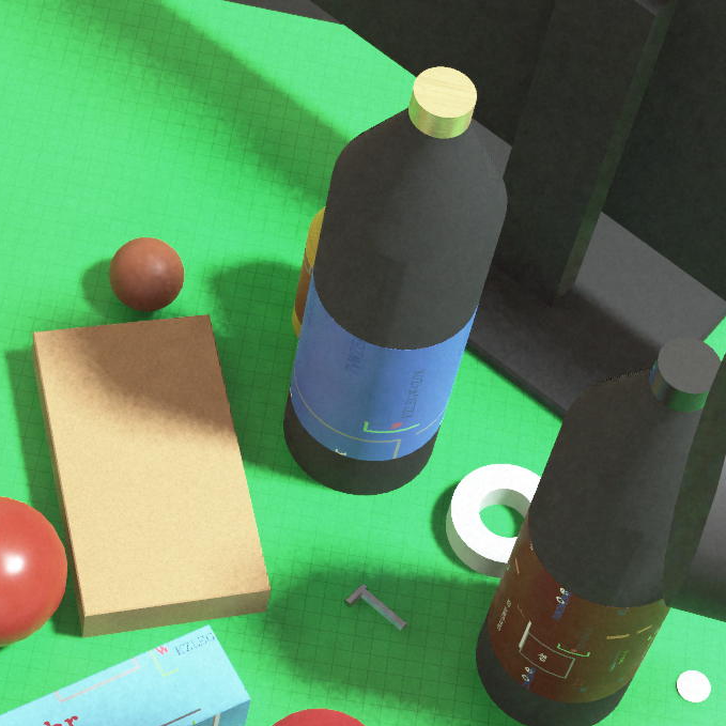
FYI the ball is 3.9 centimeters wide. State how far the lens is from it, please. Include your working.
True size = 3.9 cm (as stated)
Edge pixels: (120, 247), (172, 300)
Apparent size = sqrt((172 - 120)^2 + (300 - 247)^2) = 74 px
Focal length ≈ 2360 px
Depth = focal length * true size / apparent size = 2360 * 3.9 / 74 = 124.4 cm
